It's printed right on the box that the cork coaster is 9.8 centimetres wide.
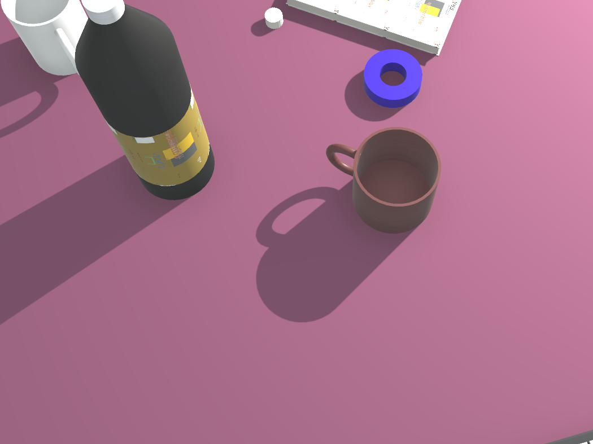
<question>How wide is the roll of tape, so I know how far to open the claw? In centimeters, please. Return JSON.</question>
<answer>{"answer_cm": 6.8}</answer>
